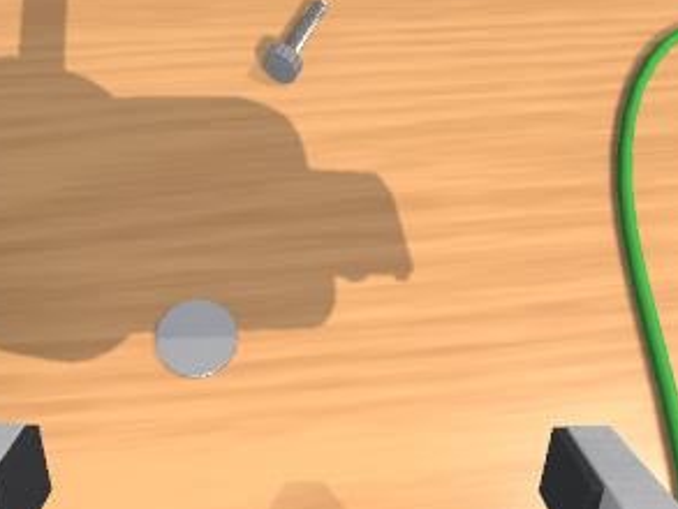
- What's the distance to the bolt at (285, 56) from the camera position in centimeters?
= 21.8
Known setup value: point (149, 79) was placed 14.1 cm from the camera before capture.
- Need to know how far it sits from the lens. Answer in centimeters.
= 14.1
